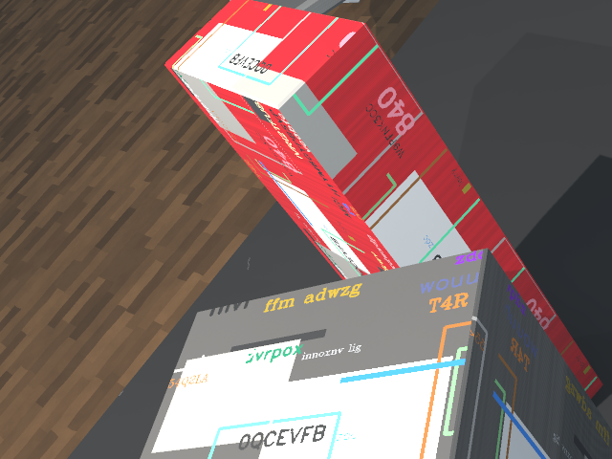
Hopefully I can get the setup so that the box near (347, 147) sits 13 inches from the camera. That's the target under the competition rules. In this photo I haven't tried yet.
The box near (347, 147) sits 12 inches from the camera.
